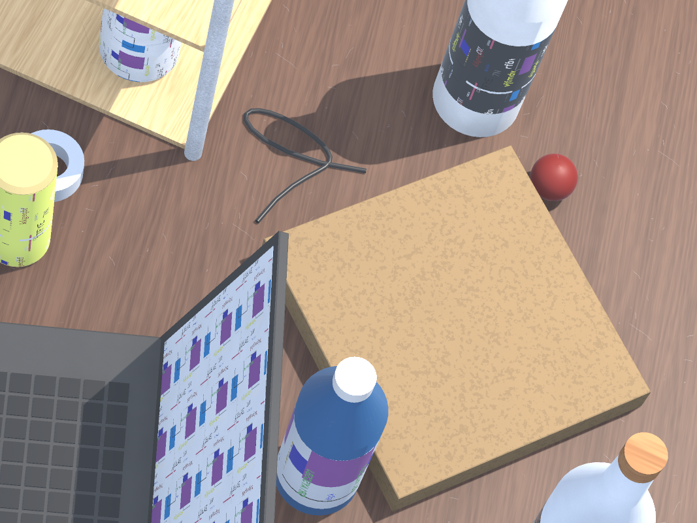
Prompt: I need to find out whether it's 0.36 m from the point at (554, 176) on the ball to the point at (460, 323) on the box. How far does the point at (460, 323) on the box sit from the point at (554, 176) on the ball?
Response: Approximately 0.16 m

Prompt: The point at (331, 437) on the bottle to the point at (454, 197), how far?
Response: Approximately 0.31 m

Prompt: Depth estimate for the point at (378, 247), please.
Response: Approximately 1.98 m

